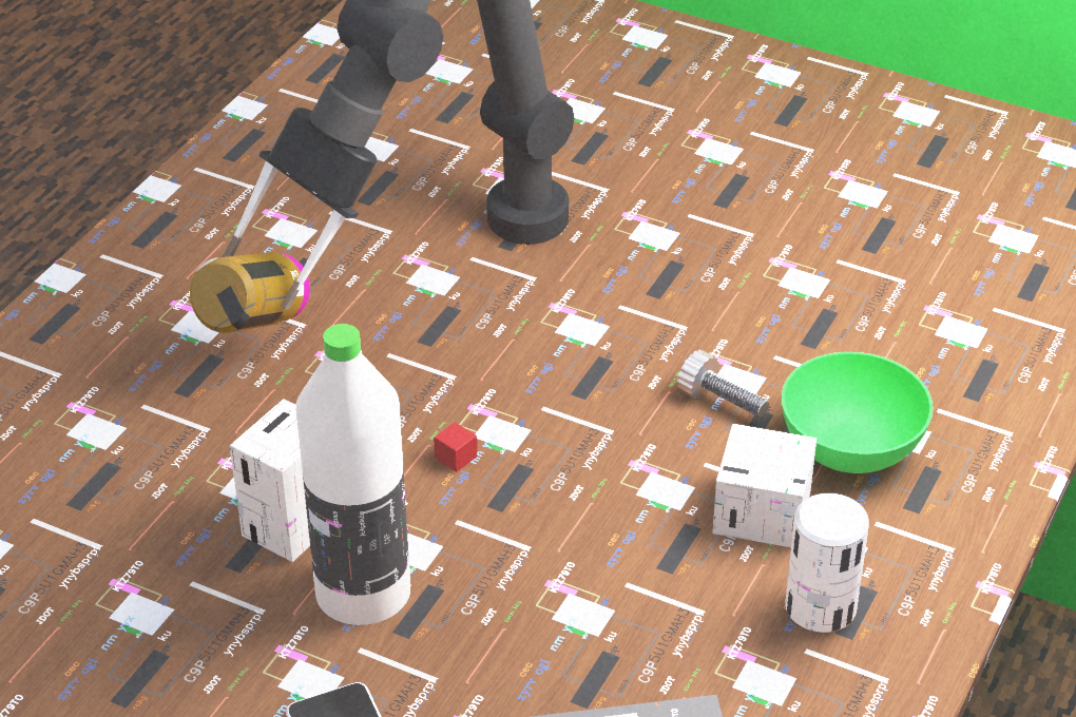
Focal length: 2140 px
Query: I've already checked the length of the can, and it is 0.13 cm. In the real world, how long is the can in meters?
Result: About 0.13 m, going by the photo. Is 0.13 cm a typo?
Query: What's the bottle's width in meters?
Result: 0.09 m
